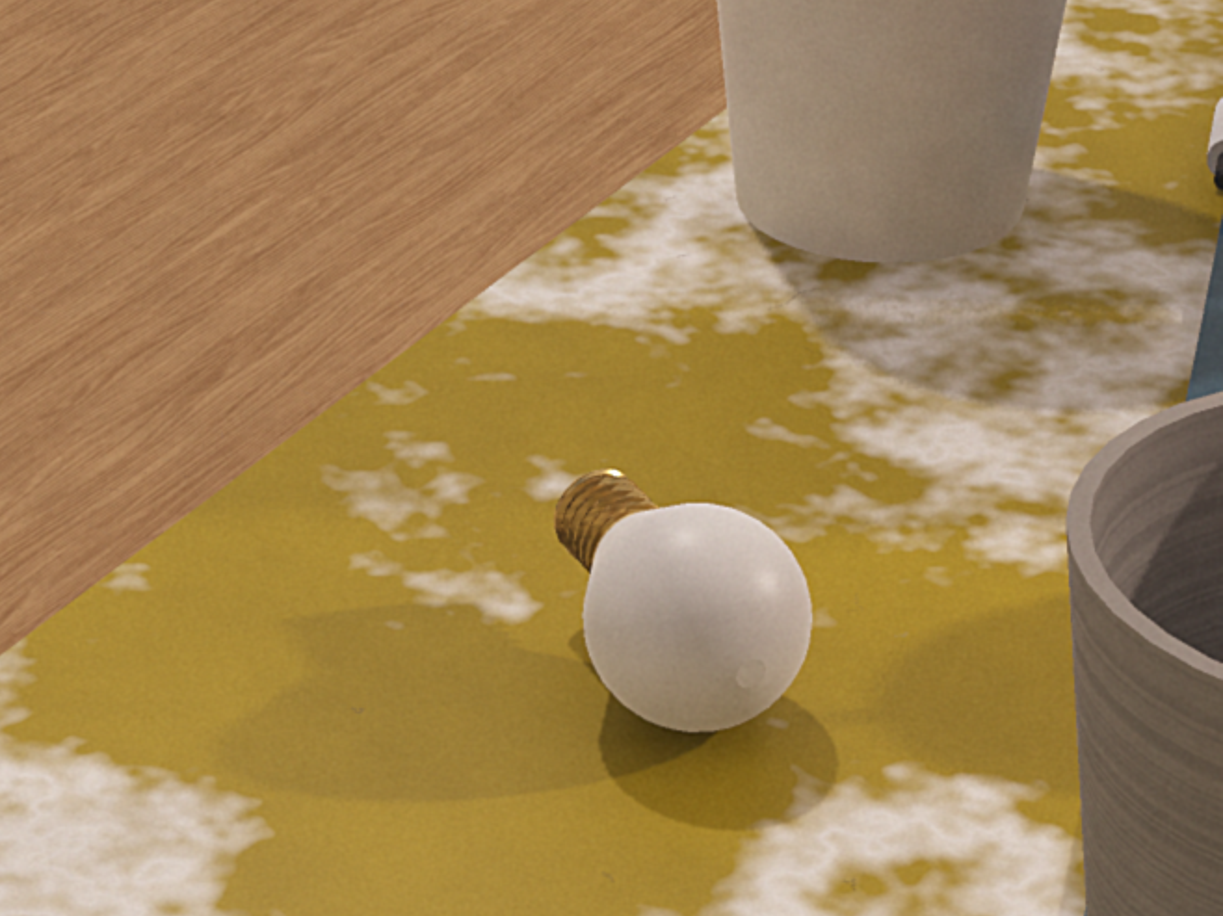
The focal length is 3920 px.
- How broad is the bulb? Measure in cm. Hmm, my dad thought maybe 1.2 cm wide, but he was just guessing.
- roughly 3.7 cm
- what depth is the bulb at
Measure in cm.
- roughly 63.8 cm
